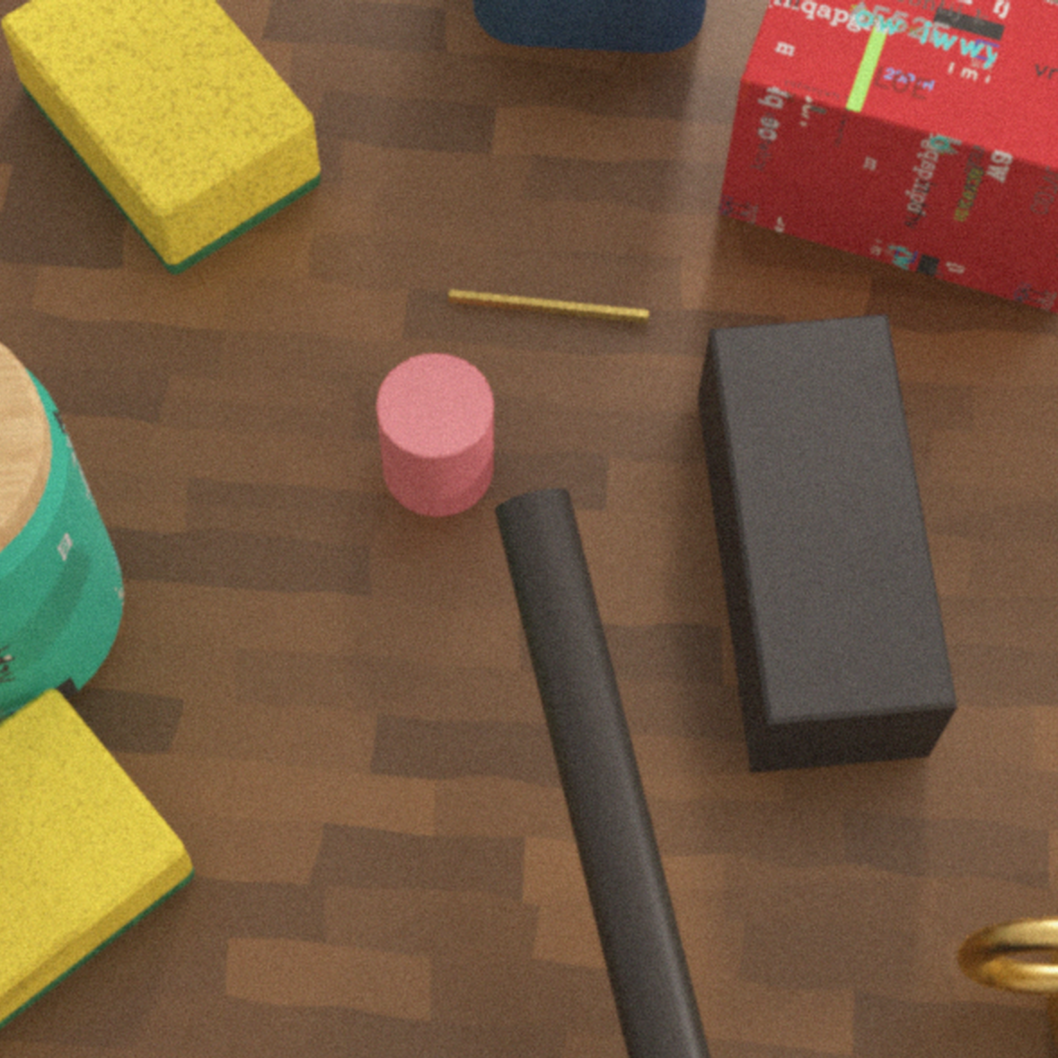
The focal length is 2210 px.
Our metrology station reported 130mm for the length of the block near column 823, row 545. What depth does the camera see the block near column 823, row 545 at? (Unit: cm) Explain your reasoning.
Actual span ≈ 13.0 cm (your figure)
Endpoints: (794, 323), (857, 762)
Span in the image = √((857 - 794)² + (762 - 323)²) = 443 px
Distance from the camera = focal length · actual span / span in the image = 2210 · 13.0 / 443 = 64.9 cm
